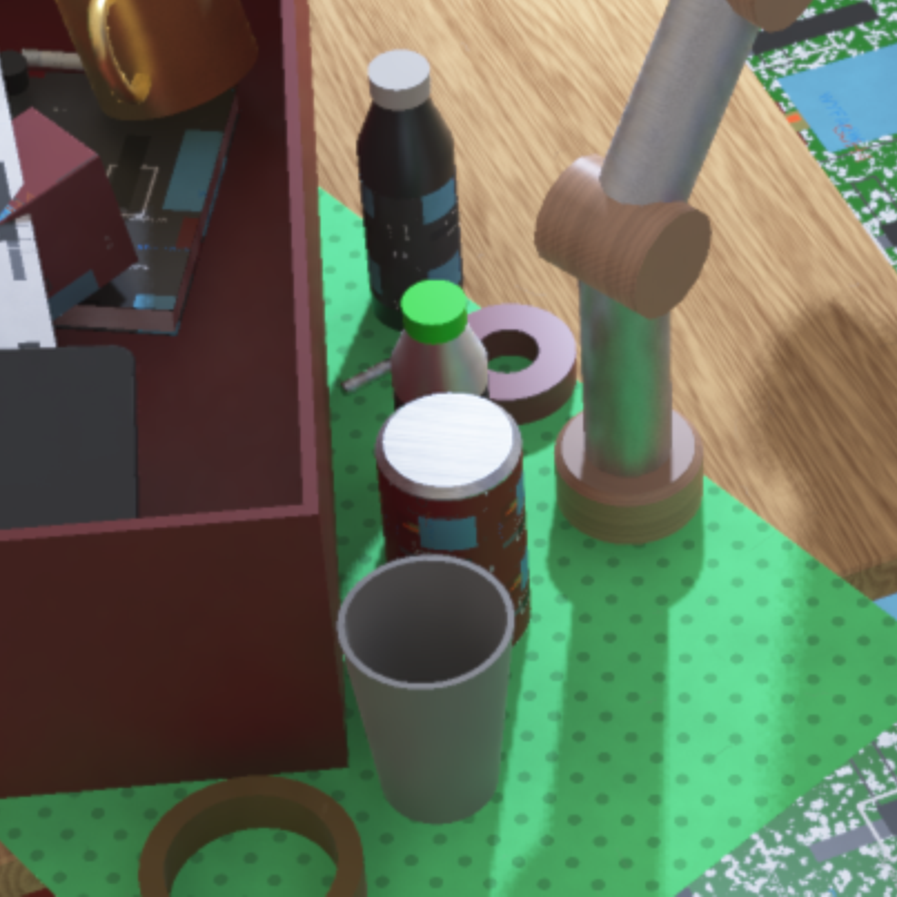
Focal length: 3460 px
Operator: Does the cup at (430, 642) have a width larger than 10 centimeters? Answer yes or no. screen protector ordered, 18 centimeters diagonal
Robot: No.
